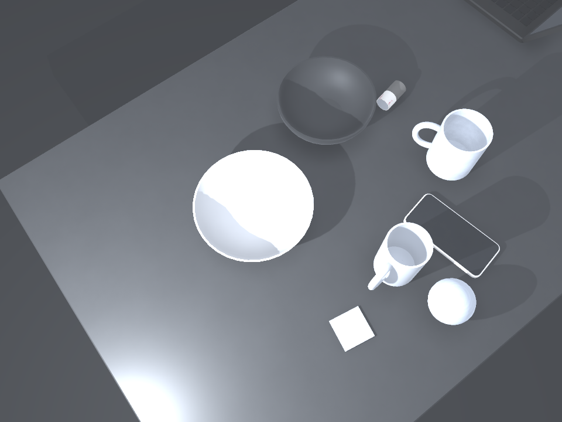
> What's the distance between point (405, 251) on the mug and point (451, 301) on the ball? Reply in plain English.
Somewhere around 4.6 in.
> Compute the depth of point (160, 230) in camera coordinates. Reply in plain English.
Roughly 33.1 in from the viewpoint.
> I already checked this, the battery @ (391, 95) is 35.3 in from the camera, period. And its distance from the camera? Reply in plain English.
According to the information above, 35.3 in.
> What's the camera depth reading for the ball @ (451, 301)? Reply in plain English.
28.6 in from the camera.
